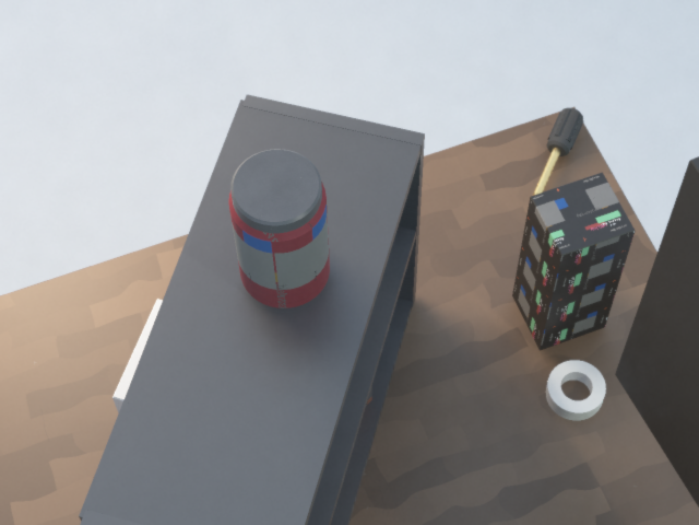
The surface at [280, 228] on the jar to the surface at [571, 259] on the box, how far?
about 0.368 m

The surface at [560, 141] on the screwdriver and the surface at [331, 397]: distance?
about 0.562 m

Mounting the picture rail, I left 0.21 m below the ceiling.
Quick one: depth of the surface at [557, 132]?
about 1.565 m

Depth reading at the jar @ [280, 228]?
about 1.044 m

